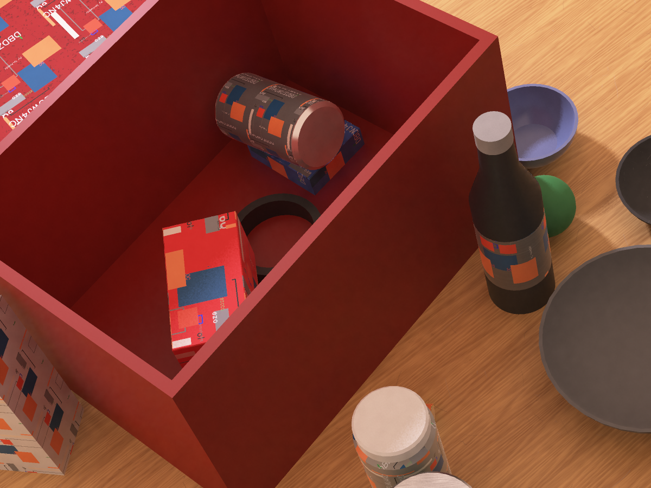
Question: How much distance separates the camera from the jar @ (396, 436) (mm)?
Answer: 1106 mm.

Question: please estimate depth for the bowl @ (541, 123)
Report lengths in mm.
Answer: 1417 mm.

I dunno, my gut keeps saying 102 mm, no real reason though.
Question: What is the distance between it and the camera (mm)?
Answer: 1417 mm.

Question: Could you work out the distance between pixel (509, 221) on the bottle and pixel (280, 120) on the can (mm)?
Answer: 268 mm.

